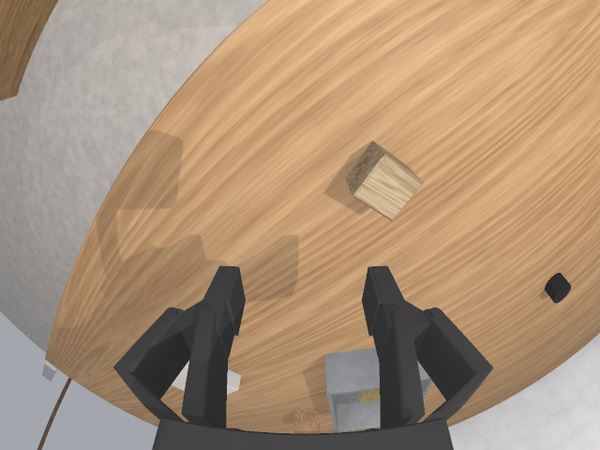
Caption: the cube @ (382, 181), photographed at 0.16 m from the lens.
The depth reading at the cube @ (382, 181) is 0.16 m.
